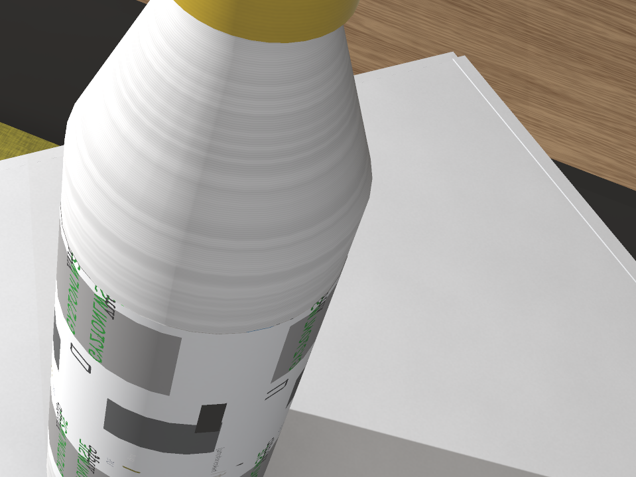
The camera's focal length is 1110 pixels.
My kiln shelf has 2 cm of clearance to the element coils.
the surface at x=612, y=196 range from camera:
89 cm
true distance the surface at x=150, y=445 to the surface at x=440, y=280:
14 cm
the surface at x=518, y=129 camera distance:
38 cm
